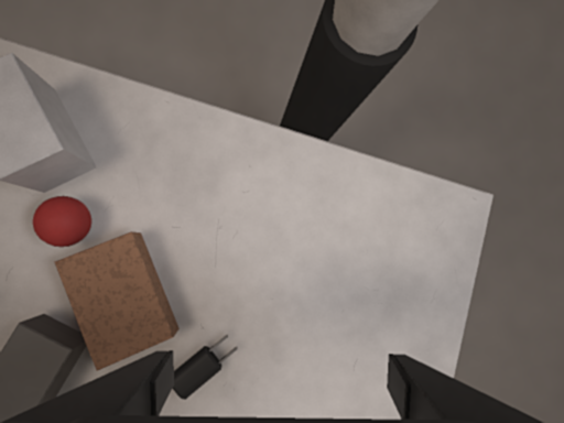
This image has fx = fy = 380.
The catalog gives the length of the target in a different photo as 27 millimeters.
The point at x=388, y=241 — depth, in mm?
343 millimeters
